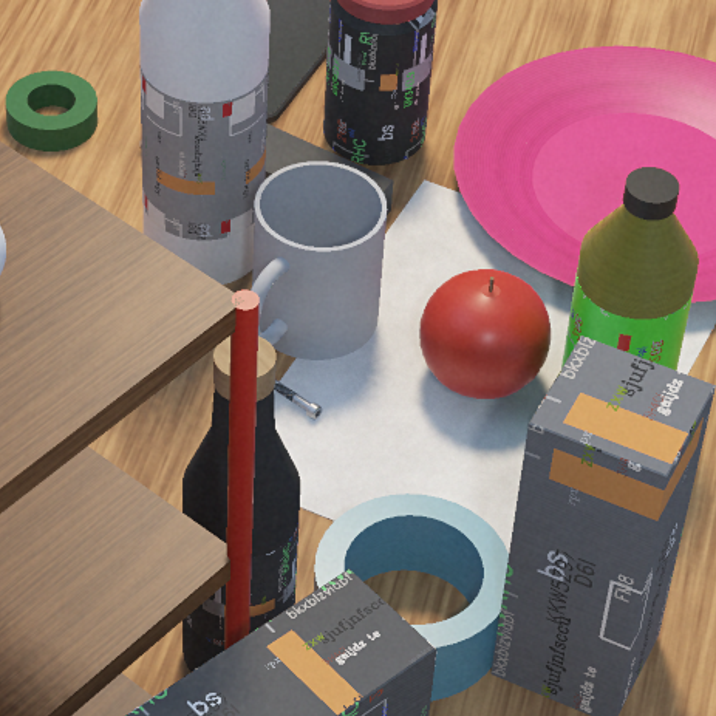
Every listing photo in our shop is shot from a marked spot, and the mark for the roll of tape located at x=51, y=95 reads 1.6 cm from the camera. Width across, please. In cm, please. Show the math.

1.6 cm can't be right, so I'll go by the picture.
Distance from the camera ≈ 161.3 cm
Edge pixels: (6, 111), (96, 111)
Apparent size = 96 - 6 = 90 px
Focal length ≈ 2450 px
Real size = distance from the camera · apparent size / focal length = 161.3 · 90 / 2450 = 5.9 cm
